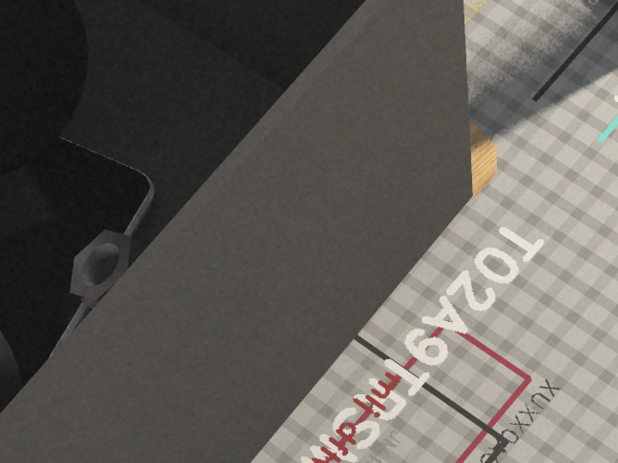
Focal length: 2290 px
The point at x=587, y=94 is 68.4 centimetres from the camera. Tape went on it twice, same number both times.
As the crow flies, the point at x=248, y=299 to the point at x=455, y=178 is 10.2 centimetres.
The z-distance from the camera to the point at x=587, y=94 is 68.4 centimetres.
